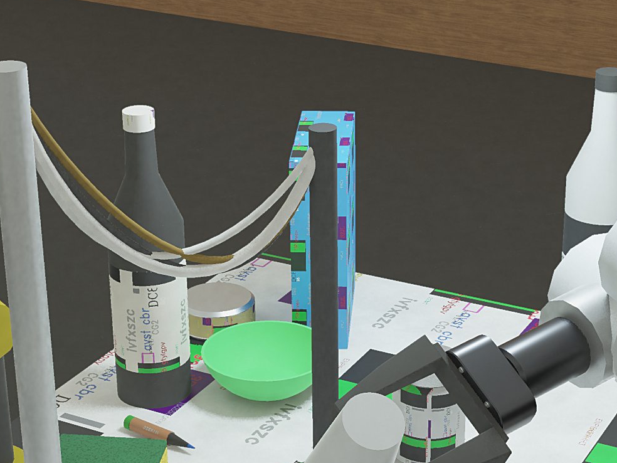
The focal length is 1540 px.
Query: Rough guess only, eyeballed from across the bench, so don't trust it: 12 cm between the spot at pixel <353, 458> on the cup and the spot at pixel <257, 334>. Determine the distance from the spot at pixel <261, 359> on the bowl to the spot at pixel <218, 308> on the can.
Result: ~8.9 cm.
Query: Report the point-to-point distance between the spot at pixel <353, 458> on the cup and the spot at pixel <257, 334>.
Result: ~52.3 cm.
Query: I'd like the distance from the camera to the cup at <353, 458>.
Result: ~110.8 cm.
